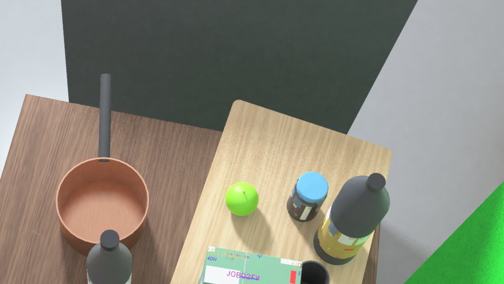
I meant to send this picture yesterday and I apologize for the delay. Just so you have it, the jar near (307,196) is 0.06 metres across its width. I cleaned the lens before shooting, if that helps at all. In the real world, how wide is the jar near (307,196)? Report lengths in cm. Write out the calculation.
Actual size = 6.0 cm, as given
Answer: 6.0 cm
